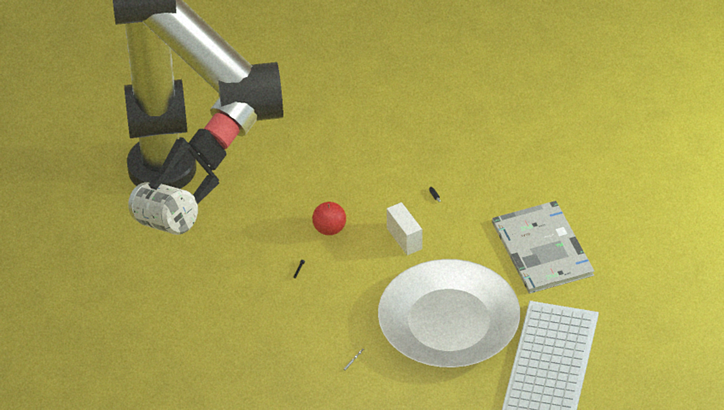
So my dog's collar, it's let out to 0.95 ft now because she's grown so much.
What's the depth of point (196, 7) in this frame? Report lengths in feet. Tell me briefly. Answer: Around 17.9 ft.
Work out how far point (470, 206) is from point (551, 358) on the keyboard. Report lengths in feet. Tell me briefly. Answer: approx 1.4 ft
